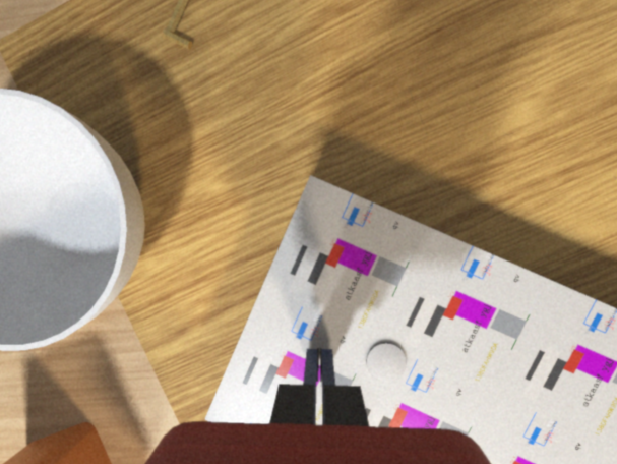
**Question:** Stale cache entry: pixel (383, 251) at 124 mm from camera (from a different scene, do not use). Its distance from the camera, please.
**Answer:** 170 mm

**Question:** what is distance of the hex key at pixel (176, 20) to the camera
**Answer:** 199 mm

